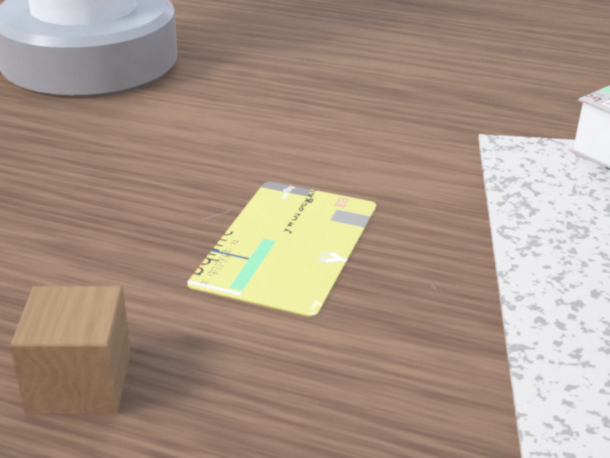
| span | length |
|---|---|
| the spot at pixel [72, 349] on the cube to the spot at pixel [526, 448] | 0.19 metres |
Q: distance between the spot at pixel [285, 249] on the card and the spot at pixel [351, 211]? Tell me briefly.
I get 0.054 metres.

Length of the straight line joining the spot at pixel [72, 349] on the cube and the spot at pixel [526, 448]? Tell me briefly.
I get 0.19 metres.

